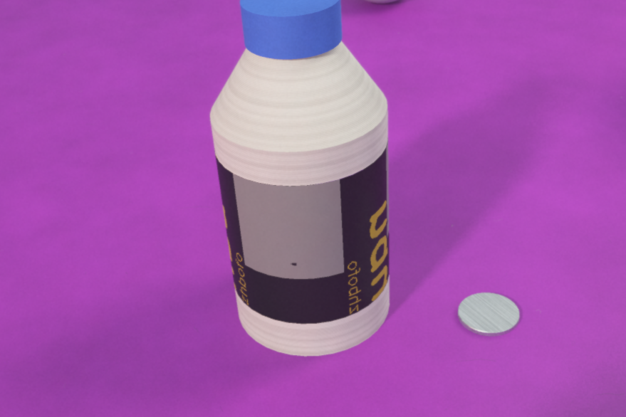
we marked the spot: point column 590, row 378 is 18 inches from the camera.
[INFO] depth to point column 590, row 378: 18 inches.
